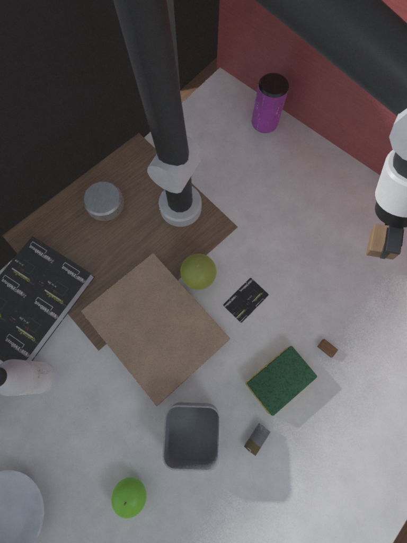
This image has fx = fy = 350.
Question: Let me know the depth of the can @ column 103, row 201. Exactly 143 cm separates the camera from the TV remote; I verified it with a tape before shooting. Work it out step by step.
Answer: Real size: about 8.2 cm
Edges: (86, 209), (120, 192)
Apparent size = sqrt((120 - 86)^2 + (209 - 192)^2) = 38 px
Distance from the camera = focal length * real size / apparent size = 350 * 8.2 / 38 = 75.5 cm
